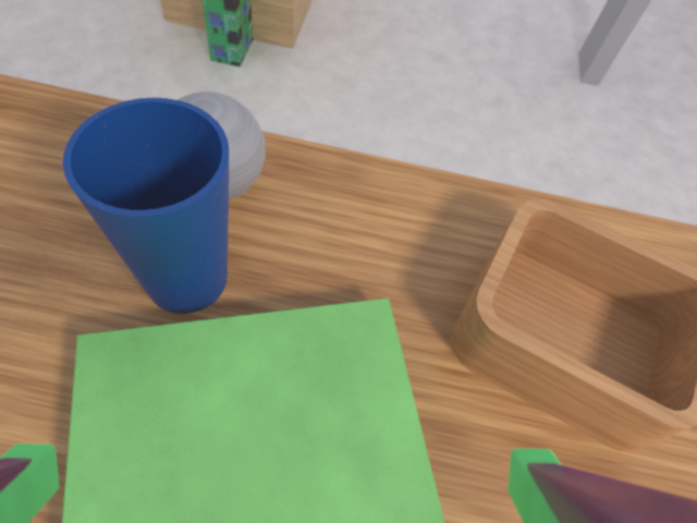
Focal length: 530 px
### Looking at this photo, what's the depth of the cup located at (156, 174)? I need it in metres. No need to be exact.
around 0.27 m

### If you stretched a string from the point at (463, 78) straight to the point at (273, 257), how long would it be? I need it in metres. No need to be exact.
around 1.4 m

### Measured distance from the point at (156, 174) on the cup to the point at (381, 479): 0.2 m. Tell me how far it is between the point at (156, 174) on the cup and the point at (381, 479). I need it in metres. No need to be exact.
0.2 m

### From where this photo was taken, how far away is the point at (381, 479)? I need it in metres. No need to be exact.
around 0.26 m

